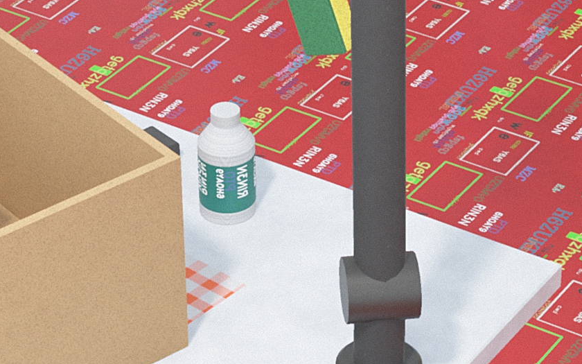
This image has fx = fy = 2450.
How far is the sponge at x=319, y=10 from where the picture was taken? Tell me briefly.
The camera sees the sponge at x=319, y=10 at a depth of 2.51 m.
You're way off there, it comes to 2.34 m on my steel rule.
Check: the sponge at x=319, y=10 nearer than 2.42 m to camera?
Yes.
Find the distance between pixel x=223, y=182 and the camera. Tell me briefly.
The depth of pixel x=223, y=182 is 2.34 m.
